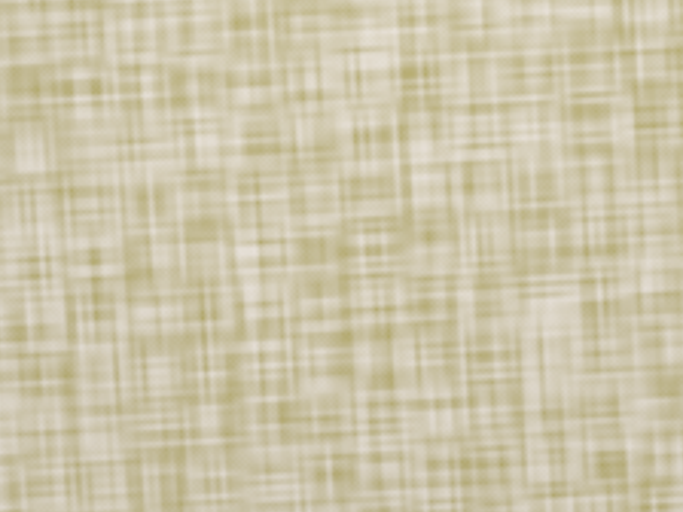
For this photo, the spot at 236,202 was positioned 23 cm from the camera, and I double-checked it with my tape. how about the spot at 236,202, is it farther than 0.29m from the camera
No
